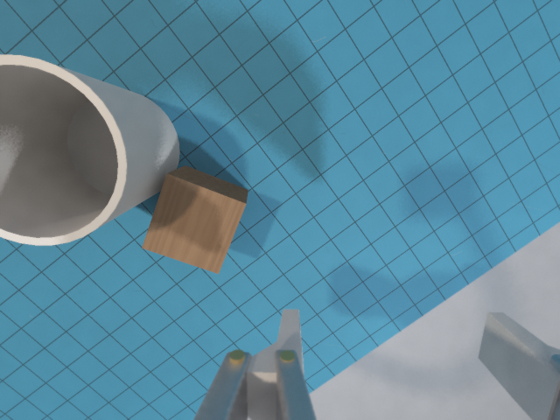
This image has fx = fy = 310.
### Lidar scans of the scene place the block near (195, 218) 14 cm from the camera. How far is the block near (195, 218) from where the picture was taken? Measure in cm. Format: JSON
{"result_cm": 14}

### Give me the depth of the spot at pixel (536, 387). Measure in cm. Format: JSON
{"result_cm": 8.7}

